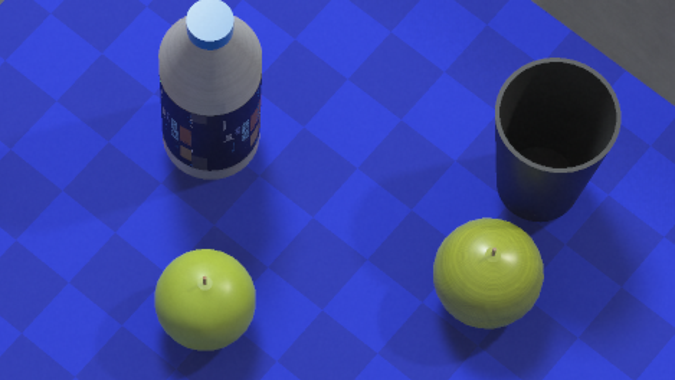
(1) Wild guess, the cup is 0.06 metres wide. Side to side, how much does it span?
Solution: I'd say 0.08 metres.
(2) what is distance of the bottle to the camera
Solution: That's 1.68 metres.
